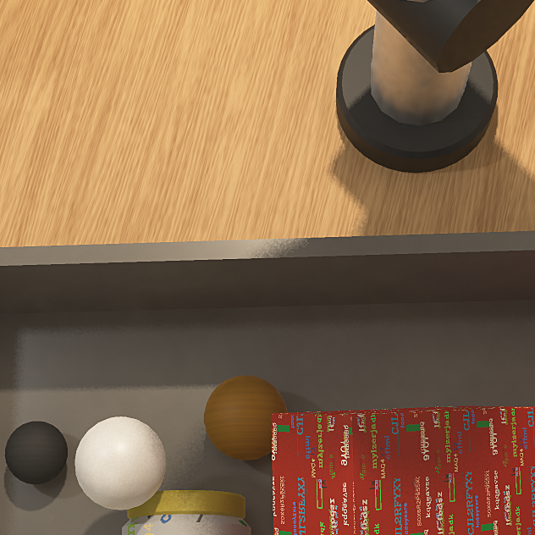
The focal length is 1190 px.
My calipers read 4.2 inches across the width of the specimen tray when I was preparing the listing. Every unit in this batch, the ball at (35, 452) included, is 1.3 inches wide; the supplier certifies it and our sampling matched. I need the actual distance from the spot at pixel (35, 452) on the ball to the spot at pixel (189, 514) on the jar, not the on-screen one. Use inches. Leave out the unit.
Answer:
3.8
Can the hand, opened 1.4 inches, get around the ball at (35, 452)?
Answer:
Yes
